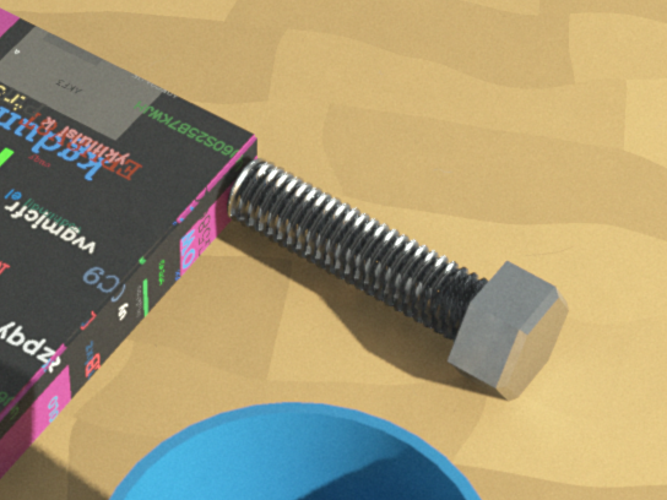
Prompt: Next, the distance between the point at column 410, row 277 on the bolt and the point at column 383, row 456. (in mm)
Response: 116 mm

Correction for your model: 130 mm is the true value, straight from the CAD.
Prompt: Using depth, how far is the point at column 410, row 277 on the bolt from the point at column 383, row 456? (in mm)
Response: 130 mm

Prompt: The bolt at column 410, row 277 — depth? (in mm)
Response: 749 mm

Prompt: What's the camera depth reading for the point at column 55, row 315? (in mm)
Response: 733 mm

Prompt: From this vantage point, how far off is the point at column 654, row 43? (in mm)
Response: 853 mm

